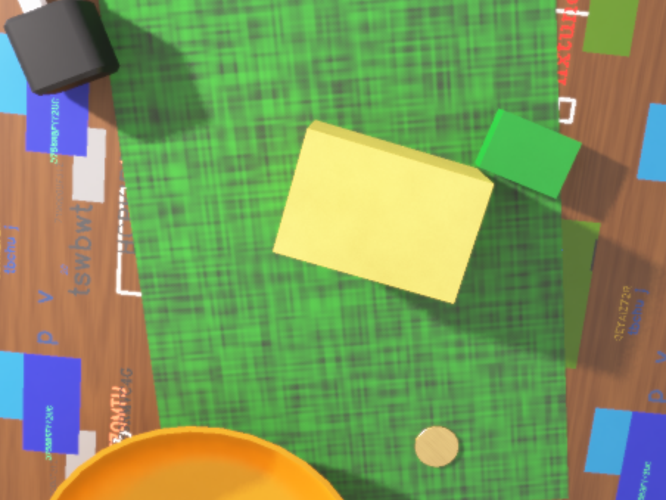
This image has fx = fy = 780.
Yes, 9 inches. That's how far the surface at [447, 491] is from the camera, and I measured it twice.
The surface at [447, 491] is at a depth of 9 inches.
